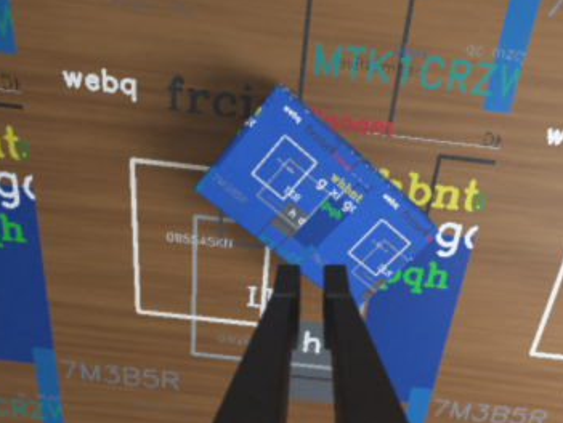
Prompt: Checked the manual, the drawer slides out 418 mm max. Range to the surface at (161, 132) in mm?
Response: ~190 mm

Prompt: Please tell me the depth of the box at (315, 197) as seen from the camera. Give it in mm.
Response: ~163 mm

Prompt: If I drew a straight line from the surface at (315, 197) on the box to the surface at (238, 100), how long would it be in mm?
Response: ~62 mm

